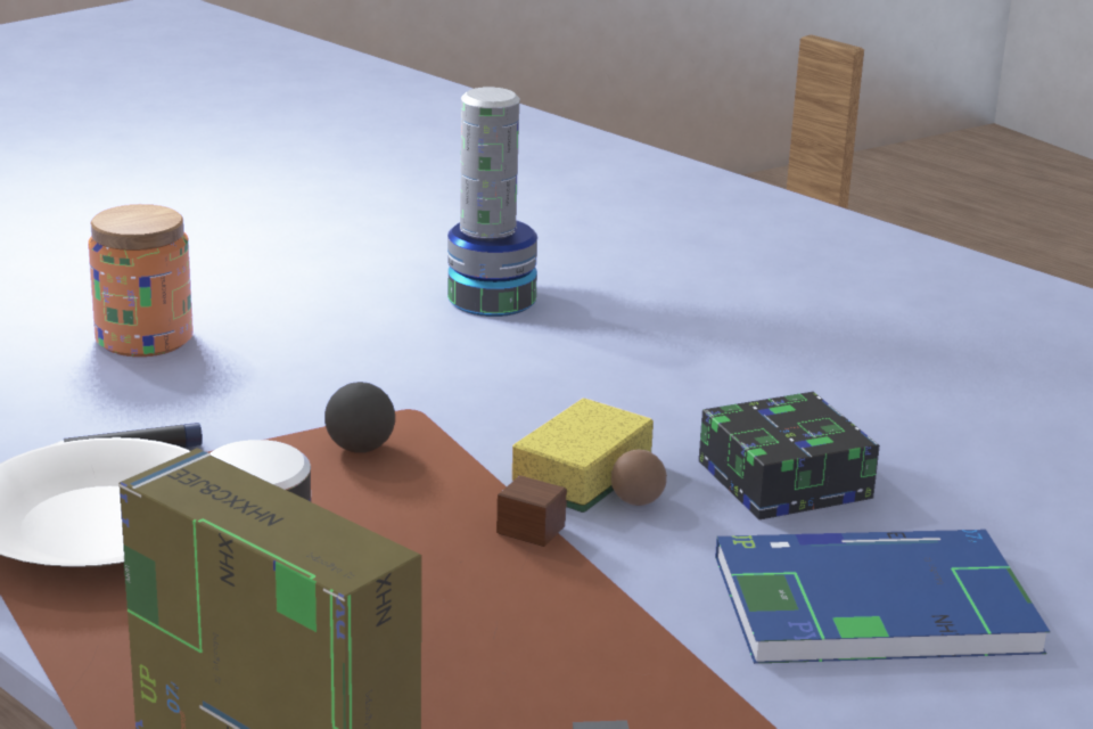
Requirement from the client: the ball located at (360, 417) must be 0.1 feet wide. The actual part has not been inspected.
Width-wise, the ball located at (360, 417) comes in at 0.2 feet.
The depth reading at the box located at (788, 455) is 4.7 feet.
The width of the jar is 0.3 feet.
